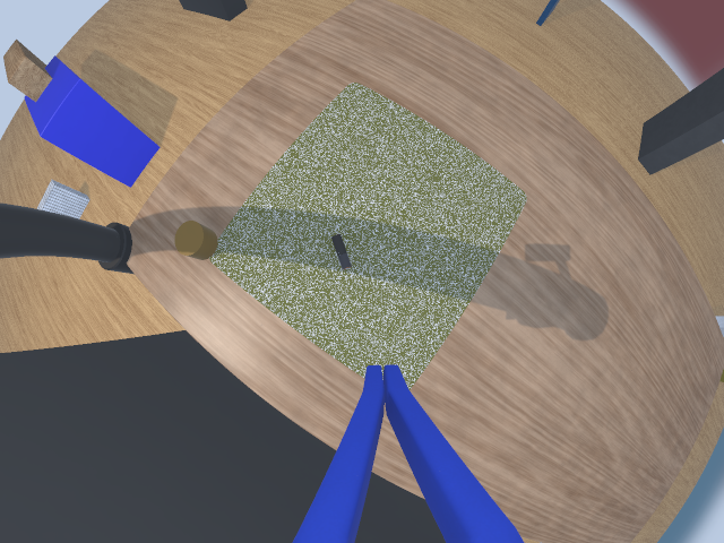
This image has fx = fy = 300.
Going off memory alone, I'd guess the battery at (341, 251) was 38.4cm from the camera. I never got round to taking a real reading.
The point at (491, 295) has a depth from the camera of 43.2cm.
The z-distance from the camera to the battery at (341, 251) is 42cm.
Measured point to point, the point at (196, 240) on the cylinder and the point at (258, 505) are 52.9cm apart.
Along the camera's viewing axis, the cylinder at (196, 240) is 38.3cm out.
